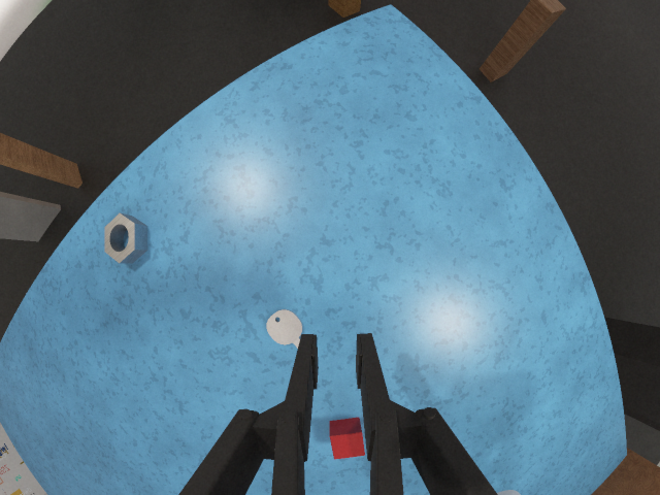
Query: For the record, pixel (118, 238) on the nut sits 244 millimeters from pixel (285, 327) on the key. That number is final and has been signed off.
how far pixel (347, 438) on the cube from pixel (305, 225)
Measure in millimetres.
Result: It comes to 241 millimeters.
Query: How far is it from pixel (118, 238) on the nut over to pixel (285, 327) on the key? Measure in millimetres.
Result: It's 244 millimeters, as stated.
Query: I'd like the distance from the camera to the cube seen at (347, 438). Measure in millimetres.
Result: 266 millimeters.
